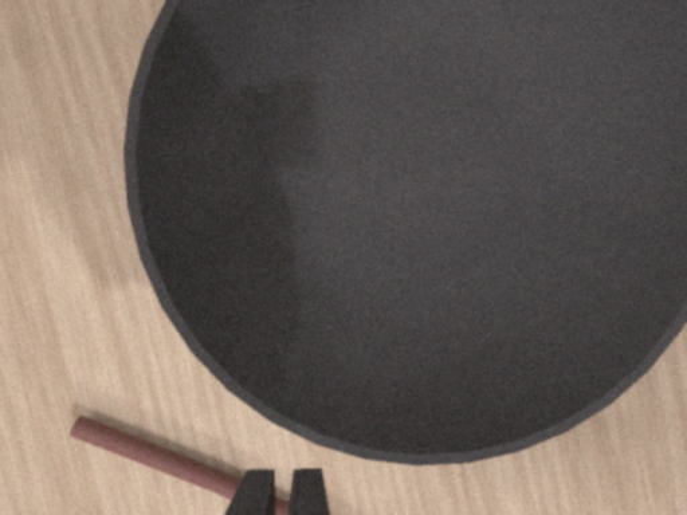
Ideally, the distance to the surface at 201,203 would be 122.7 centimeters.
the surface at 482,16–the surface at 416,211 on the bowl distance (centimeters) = 6
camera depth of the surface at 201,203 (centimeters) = 14.1
